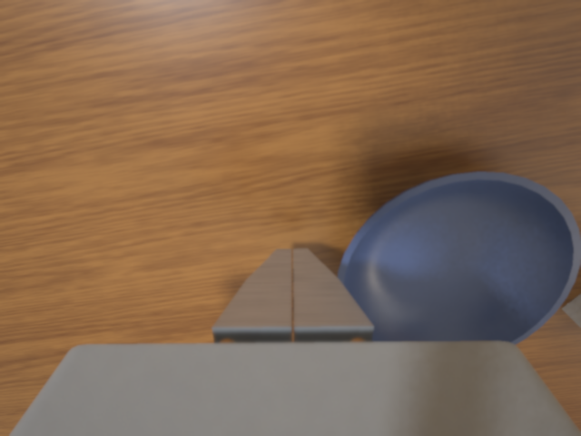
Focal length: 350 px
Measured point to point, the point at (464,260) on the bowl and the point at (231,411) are 13.6 cm apart.
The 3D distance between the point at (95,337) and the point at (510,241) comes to 21.9 cm.
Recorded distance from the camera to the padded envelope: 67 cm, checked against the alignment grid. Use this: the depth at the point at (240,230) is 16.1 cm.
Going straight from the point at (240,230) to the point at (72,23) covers 9.9 cm.
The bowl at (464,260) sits 16.3 cm from the camera.
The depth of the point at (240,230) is 16.1 cm.
